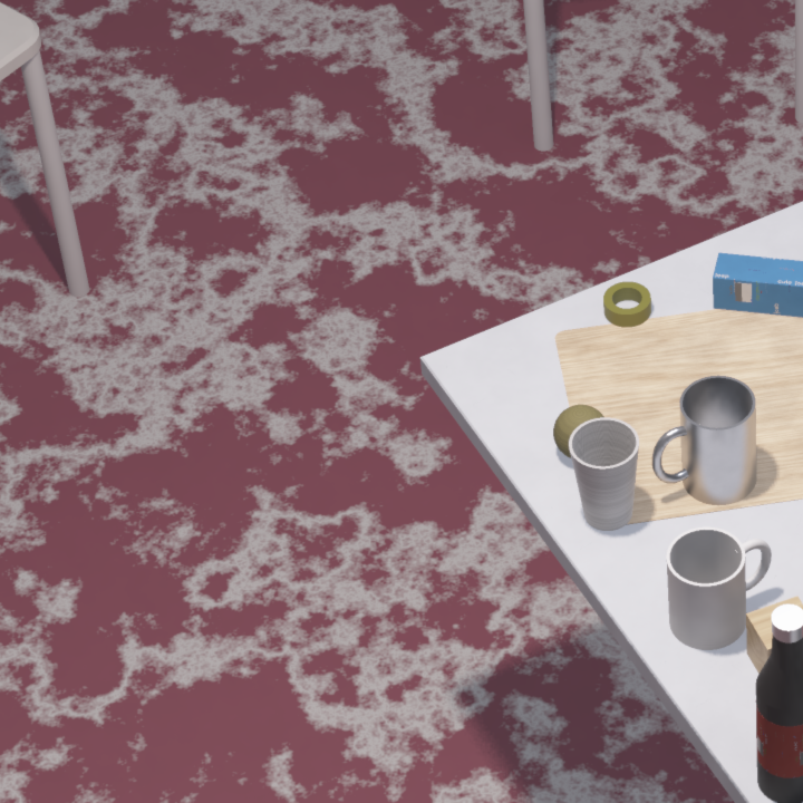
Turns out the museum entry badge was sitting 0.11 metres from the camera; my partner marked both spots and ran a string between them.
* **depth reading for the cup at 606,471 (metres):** 3.3
